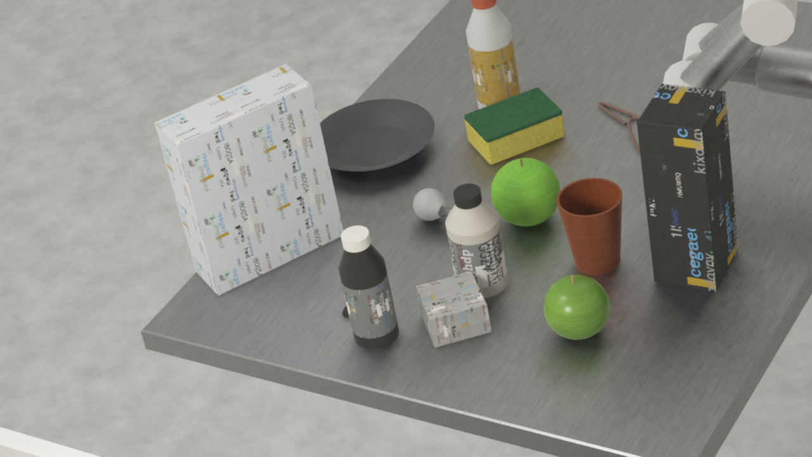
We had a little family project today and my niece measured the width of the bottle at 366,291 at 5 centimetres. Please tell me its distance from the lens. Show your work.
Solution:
True size ~ 5.0 cm (as stated)
Edges: (343, 292), (389, 282)
Size in the image = sqrt((389 - 343)**2 + (292 - 282)**2) = 47 px
Focal length ~ 2040 px
Distance = focal length * true size / size in the image = 2040 * 5.0 / 47 = 217.0 cm
